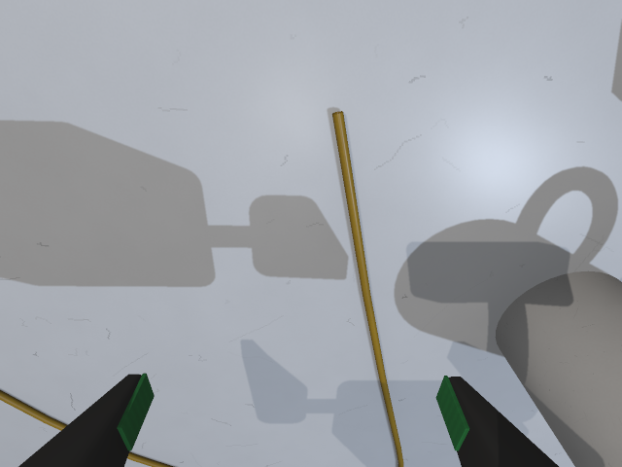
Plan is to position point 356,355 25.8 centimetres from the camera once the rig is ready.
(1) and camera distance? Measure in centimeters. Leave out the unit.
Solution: 19.7
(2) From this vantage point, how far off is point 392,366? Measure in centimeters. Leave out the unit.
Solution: 20.3
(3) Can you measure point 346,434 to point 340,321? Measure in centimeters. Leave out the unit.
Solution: 11.3
